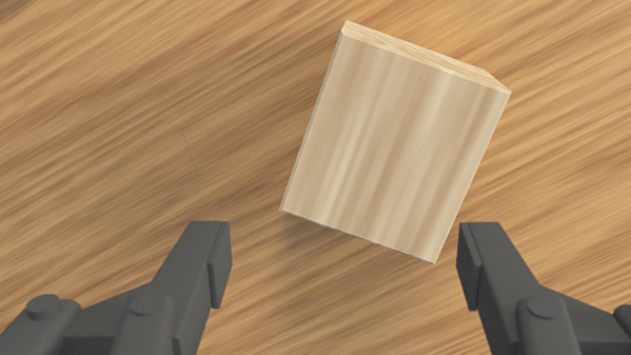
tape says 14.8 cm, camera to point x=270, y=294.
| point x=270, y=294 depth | 14.8 cm |
